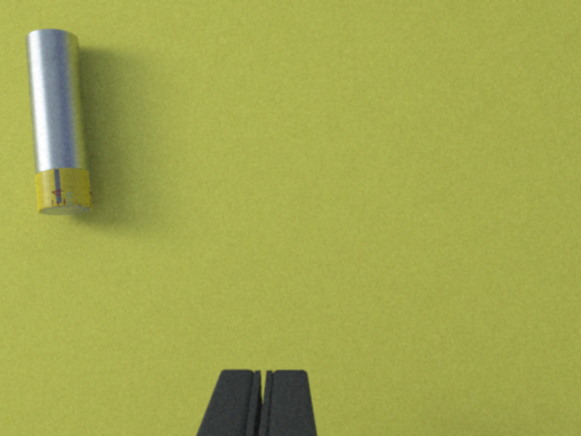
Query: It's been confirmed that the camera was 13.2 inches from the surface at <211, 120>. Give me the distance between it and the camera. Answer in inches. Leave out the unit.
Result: 13.2
